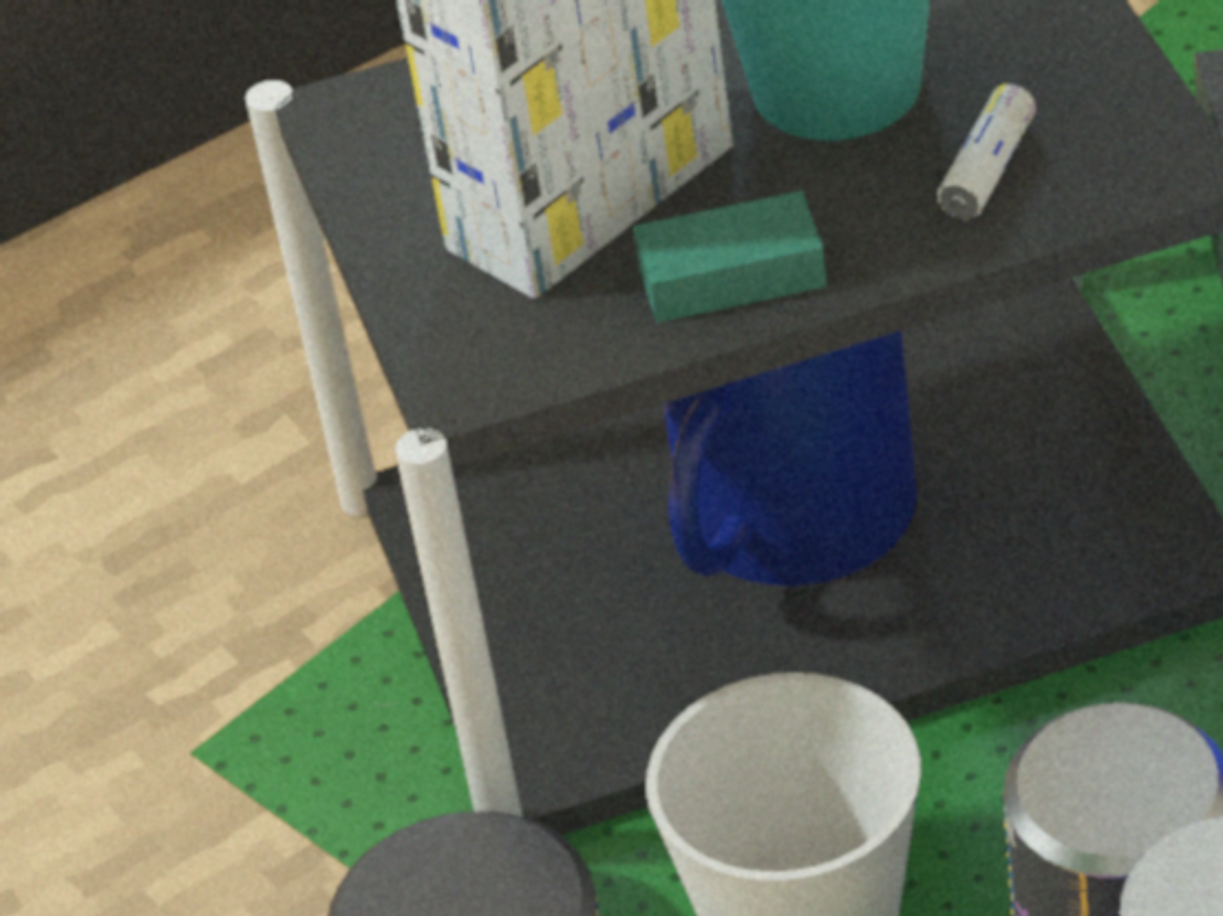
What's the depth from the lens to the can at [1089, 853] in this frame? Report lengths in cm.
115.3 centimetres
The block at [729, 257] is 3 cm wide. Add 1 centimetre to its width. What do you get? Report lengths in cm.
4 centimetres
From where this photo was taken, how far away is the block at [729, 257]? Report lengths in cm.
118.3 centimetres
